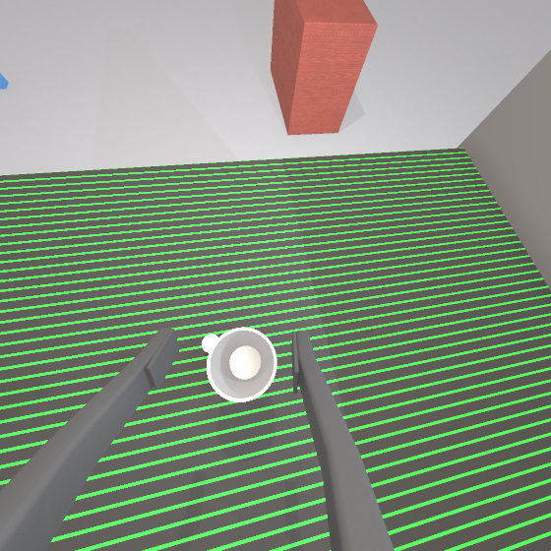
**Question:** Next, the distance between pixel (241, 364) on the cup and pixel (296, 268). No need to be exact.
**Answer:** 16 cm

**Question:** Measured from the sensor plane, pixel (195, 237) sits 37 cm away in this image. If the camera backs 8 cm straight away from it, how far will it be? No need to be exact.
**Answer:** 45 cm

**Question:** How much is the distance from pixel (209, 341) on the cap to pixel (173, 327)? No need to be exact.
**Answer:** 6 cm

